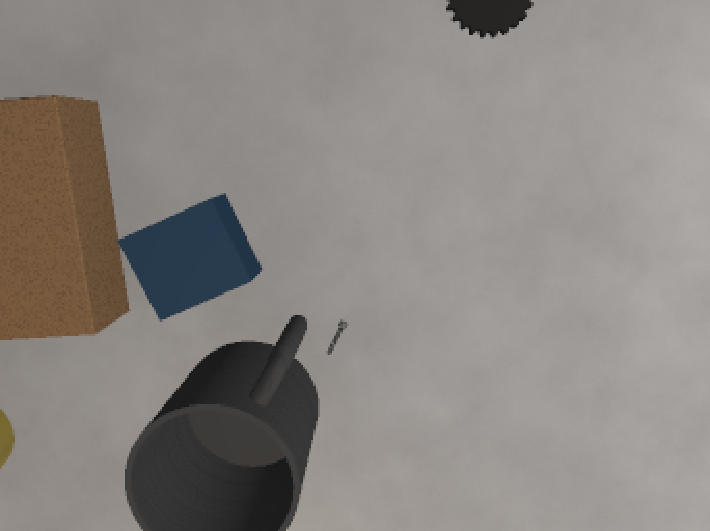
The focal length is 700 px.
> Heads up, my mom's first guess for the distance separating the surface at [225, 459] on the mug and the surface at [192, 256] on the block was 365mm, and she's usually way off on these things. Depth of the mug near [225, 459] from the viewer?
Approximately 416mm
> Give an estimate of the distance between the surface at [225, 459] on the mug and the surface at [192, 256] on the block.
Approximately 131mm
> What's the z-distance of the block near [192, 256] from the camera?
Approximately 364mm
